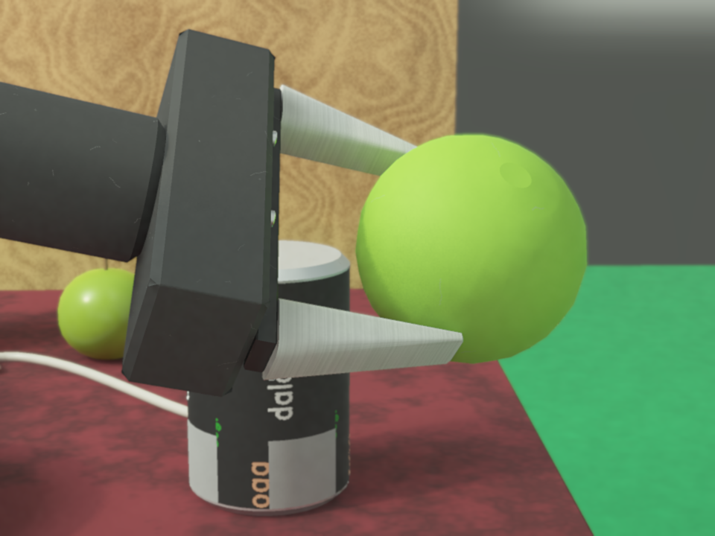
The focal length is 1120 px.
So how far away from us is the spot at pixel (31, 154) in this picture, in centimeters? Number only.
30.3
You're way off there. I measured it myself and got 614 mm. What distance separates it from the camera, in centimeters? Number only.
61.4
